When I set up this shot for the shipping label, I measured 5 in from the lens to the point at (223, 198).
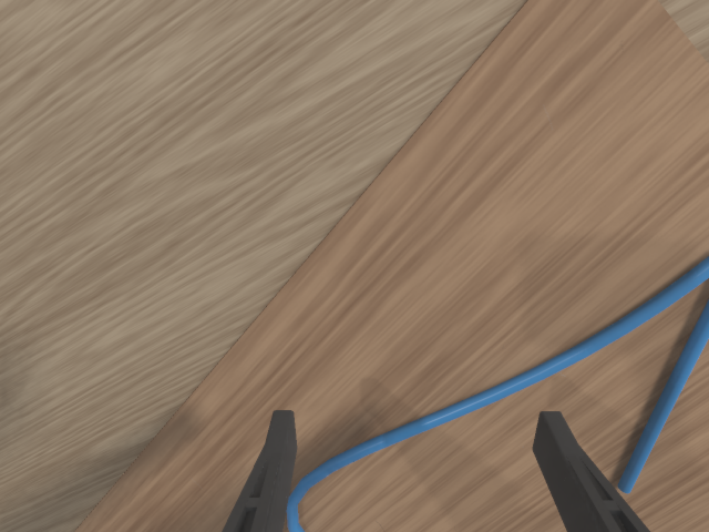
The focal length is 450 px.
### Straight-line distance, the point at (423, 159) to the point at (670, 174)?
Straight line: 2.7 in.

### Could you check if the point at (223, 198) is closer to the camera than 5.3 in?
Yes

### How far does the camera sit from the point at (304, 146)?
The depth is 4.8 in.

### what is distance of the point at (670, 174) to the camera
The depth is 4.9 in.

